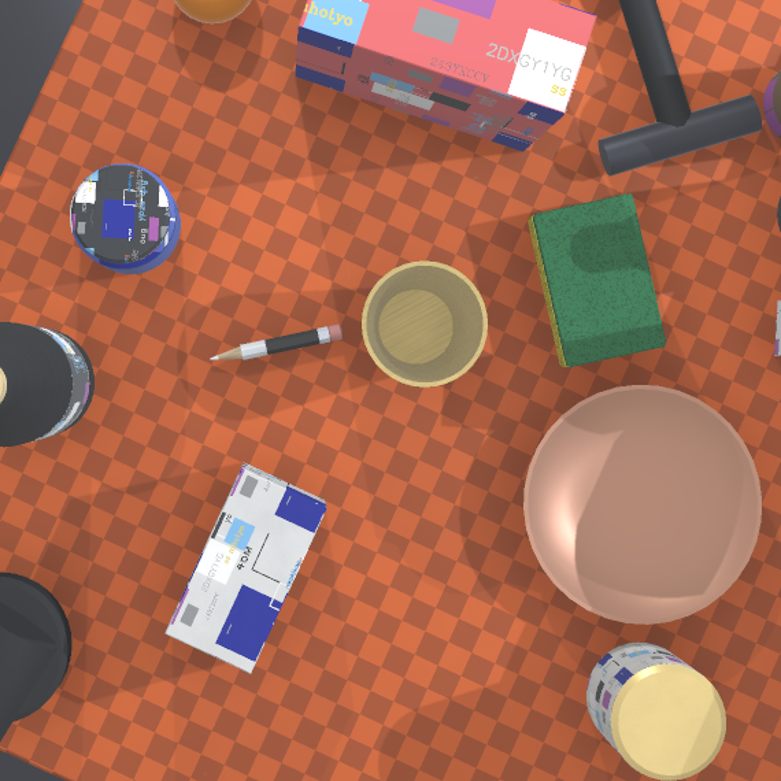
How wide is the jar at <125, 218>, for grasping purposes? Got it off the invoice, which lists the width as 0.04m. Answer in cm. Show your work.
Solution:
Actual size = 4.0 cm (your figure)
Answer: 4.0 cm
